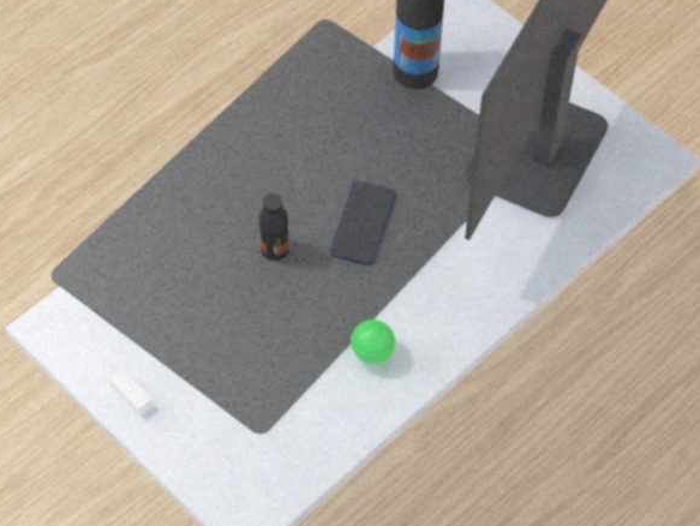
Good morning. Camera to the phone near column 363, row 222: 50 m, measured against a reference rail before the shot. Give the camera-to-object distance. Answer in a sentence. 50 m can't be right. It looks like about 2.82 m.
